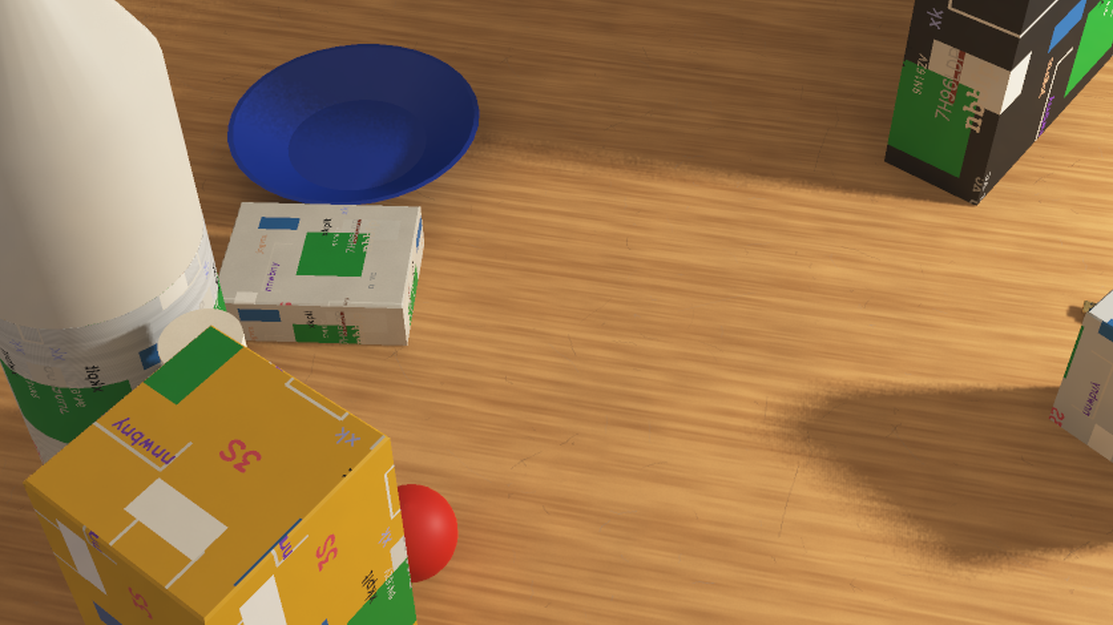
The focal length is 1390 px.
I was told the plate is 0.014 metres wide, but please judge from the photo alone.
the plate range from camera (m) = 0.81
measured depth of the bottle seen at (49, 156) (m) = 0.445
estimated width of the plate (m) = 0.14
